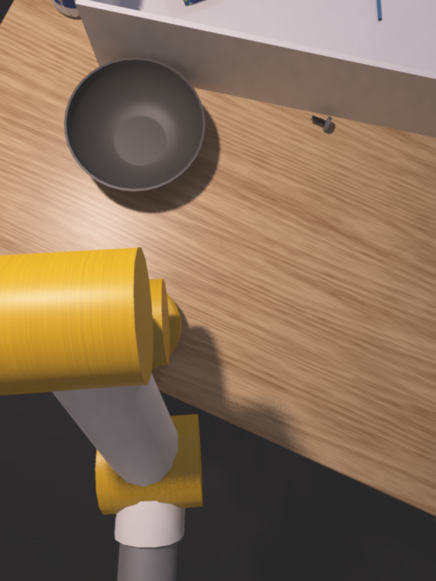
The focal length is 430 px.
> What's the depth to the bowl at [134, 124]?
Looks like 24 inches.
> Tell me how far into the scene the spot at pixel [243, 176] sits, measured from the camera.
24 inches.
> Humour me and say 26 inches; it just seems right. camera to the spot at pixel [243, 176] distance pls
The depth is 24 inches.
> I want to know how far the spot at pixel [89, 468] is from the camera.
50 inches, roughly.
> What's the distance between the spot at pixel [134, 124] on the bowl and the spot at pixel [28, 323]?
Roughly 17 inches in a straight line.
